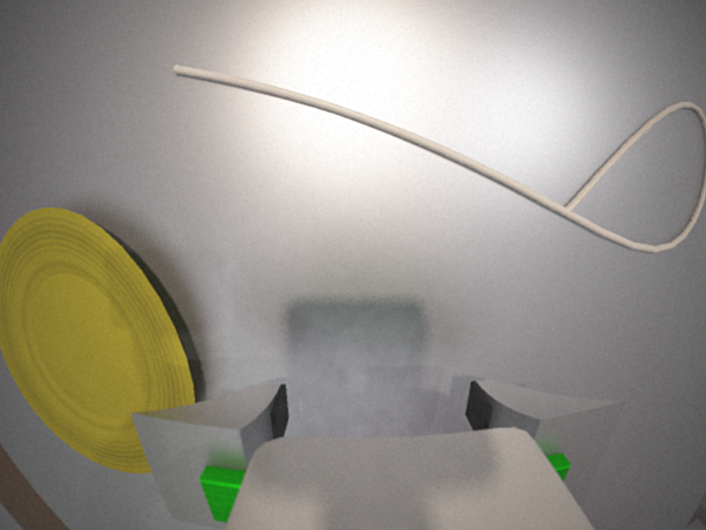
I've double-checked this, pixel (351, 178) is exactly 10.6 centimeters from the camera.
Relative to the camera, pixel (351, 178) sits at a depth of 10.6 centimeters.
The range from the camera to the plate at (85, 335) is 11.4 centimeters.
